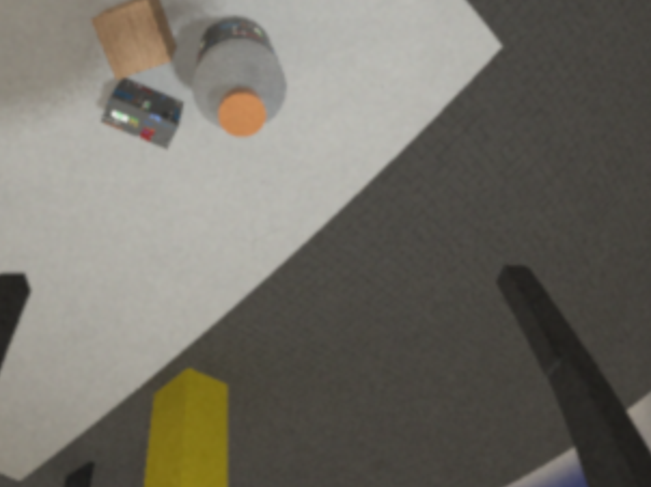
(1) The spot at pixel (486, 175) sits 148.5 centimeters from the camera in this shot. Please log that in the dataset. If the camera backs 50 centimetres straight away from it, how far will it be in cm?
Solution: 198.5 centimetres
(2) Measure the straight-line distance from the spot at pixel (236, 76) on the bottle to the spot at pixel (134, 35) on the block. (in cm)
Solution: 12 centimetres
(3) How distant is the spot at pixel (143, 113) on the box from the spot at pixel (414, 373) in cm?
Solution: 202.6 centimetres
